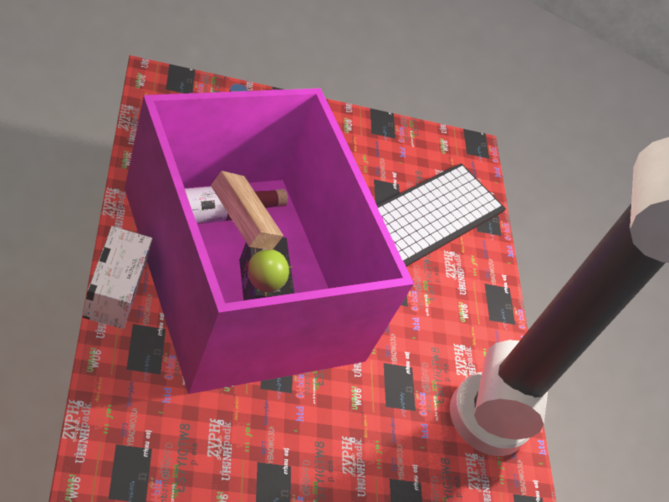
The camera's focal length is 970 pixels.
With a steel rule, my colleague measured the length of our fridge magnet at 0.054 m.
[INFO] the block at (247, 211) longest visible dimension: 0.15 m
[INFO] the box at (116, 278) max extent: 0.14 m
